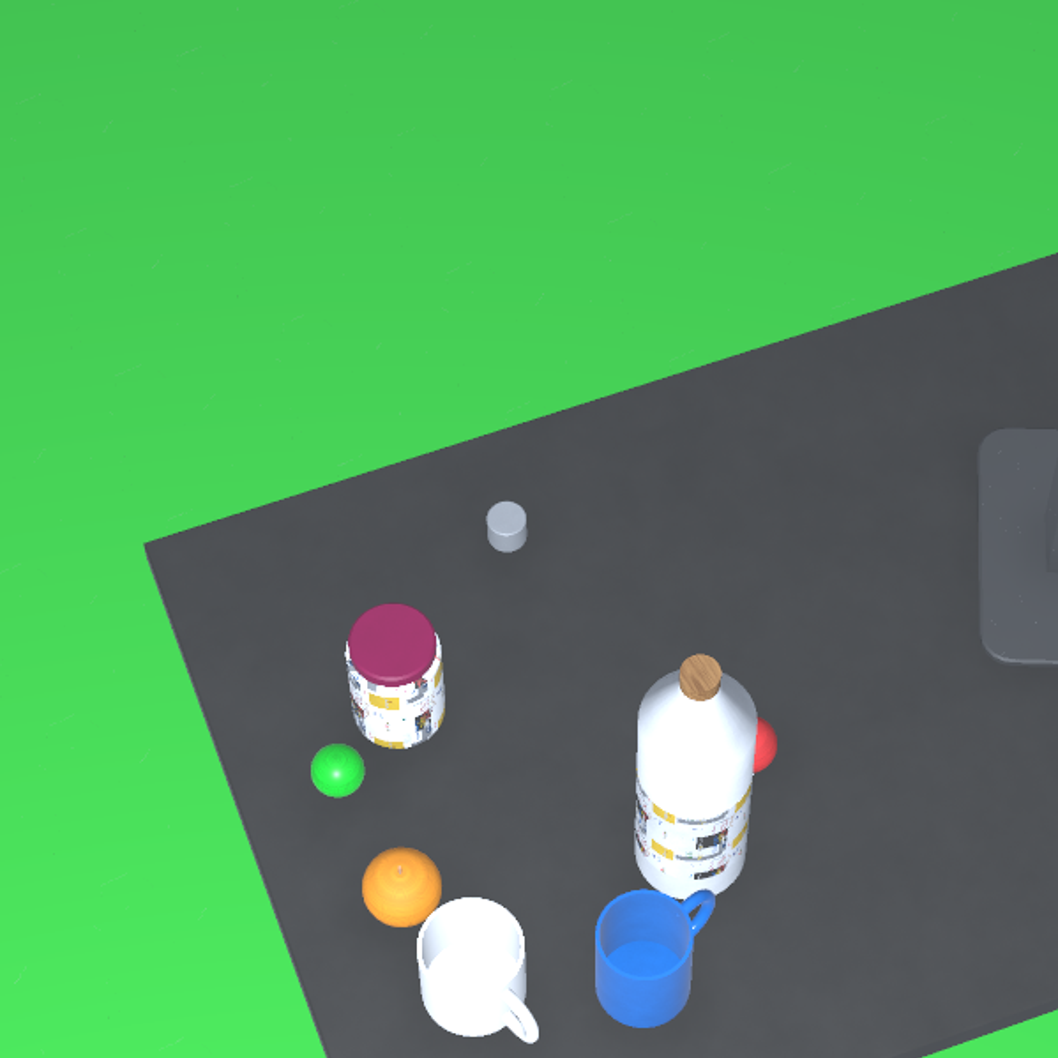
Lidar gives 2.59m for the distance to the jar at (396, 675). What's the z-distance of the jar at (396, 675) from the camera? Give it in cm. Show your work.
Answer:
Depth = 259.0 cm (as stated)
There's nothing to calculate: the depth is 259.0 cm.
